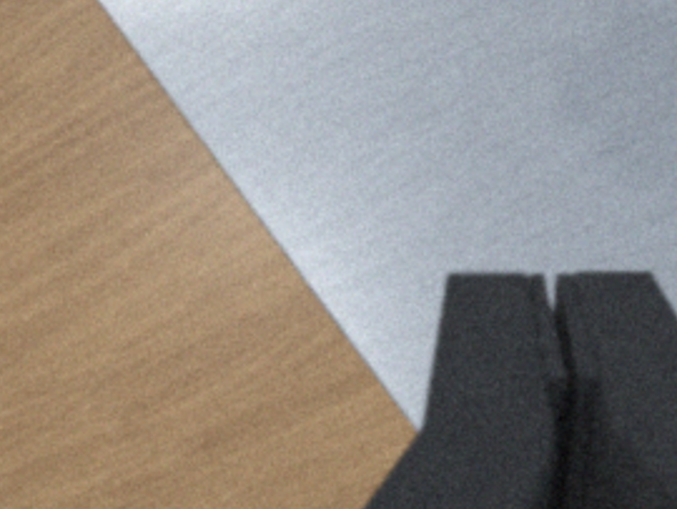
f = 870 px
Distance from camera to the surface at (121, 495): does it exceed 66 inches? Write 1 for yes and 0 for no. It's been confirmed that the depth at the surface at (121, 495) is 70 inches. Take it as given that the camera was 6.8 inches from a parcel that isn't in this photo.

1

